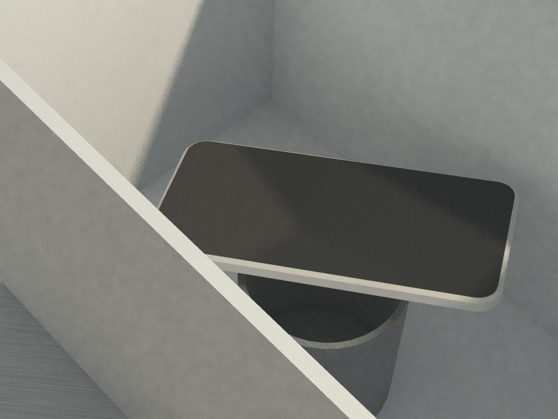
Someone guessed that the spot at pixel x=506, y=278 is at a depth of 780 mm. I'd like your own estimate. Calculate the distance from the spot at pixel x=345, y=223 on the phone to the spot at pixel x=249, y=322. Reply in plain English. Roughly 154 mm.
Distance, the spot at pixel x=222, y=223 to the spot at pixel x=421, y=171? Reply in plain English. Close to 97 mm.
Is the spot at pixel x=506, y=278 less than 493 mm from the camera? No.
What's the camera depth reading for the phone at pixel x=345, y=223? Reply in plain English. Close to 552 mm.
